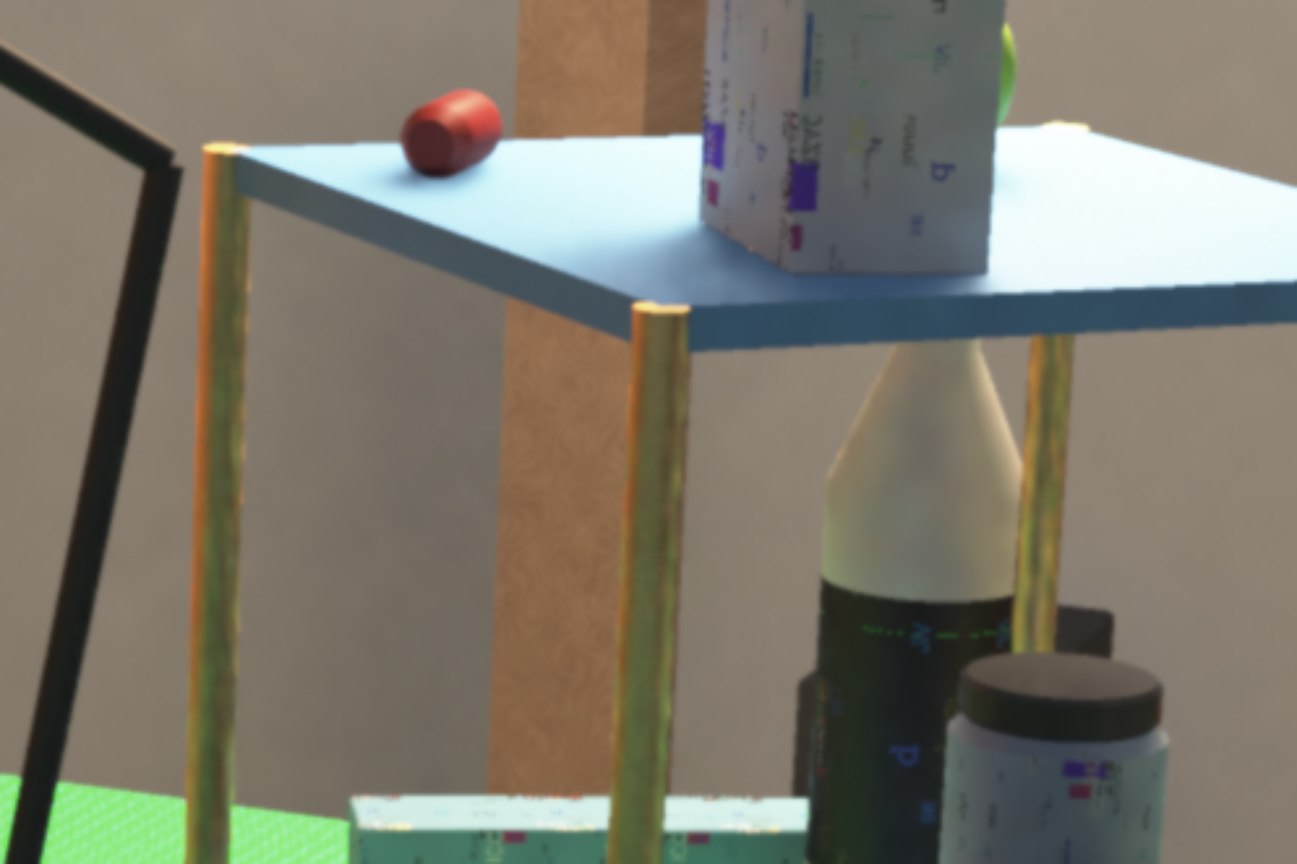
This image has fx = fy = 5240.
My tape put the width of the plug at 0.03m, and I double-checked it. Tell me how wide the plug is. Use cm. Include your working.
Real size ≈ 3.0 cm (given)
So the width is 3.0 cm.
